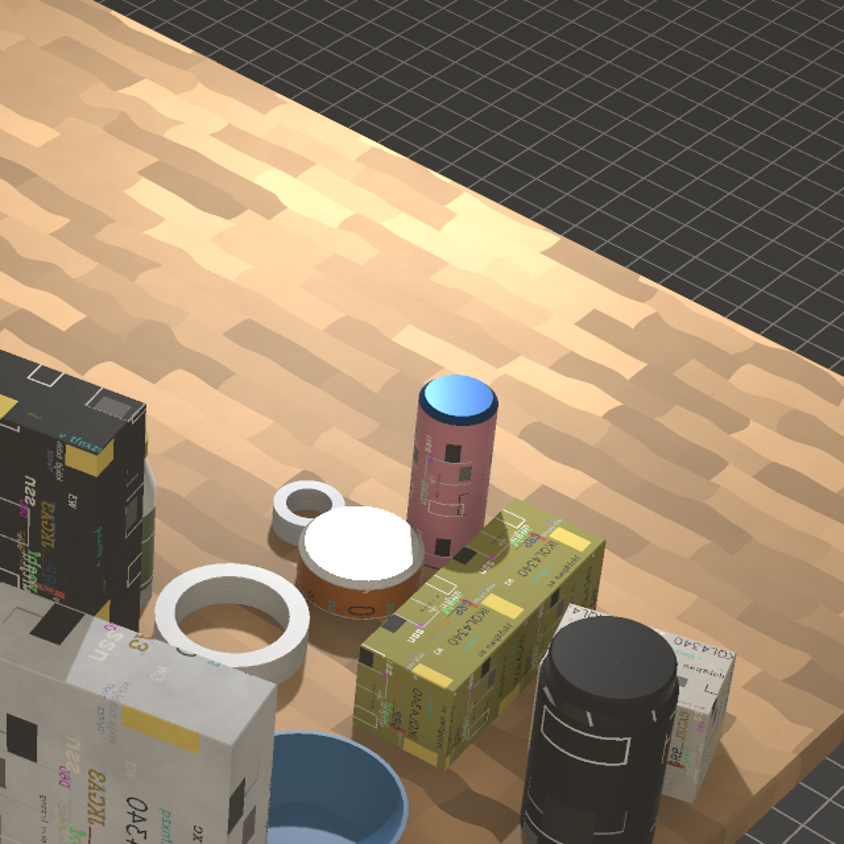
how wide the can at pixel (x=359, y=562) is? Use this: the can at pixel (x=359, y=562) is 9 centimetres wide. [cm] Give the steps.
Real size: about 9.0 cm (your figure)
No estimate is needed, so the answer is 9.0 cm.
